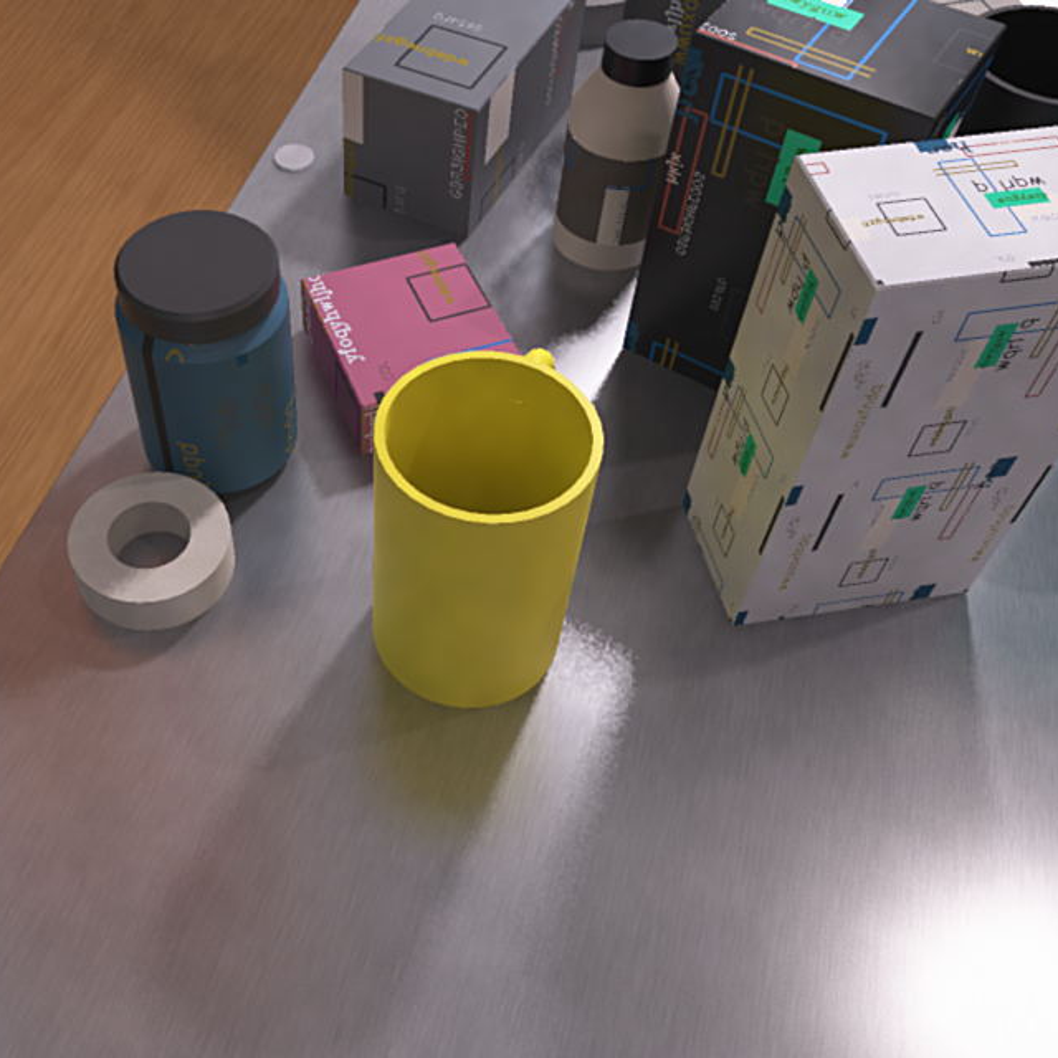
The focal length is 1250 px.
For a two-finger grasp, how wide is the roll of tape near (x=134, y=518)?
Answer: 2.4 in
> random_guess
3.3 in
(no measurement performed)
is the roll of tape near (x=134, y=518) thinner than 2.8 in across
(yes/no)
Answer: Yes
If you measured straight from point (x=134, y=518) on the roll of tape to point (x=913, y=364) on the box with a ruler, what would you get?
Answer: 11.1 in
